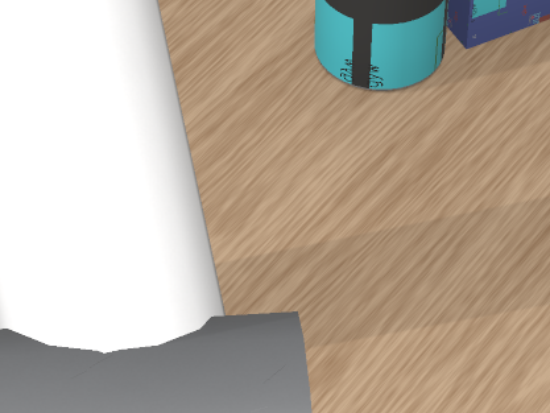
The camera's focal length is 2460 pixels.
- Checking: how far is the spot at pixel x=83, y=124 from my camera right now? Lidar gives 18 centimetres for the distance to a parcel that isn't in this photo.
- Roughly 59.1 centimetres
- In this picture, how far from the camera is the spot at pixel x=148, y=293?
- Roughly 58.2 centimetres
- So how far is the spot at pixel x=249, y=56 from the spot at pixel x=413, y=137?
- Roughly 9.9 centimetres
